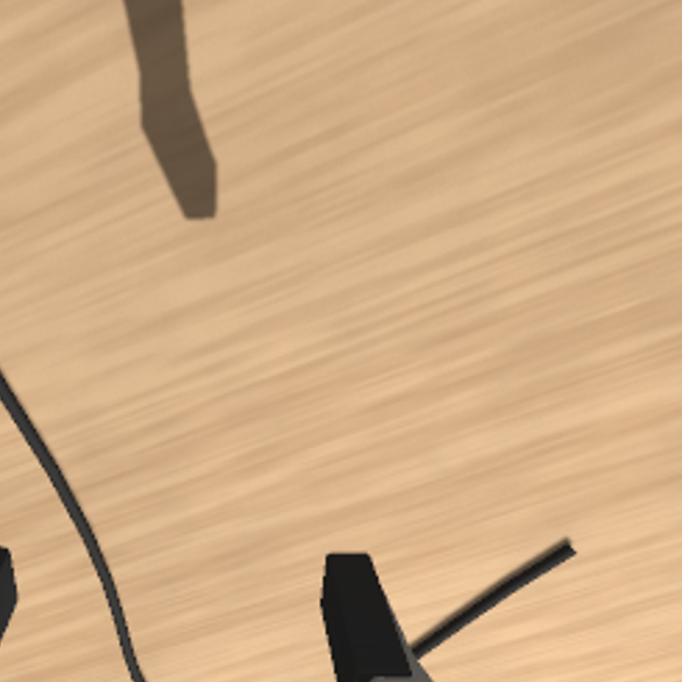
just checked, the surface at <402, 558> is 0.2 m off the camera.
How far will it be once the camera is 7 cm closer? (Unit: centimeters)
13 cm.

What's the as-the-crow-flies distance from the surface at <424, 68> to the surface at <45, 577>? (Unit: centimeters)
18.3 cm.

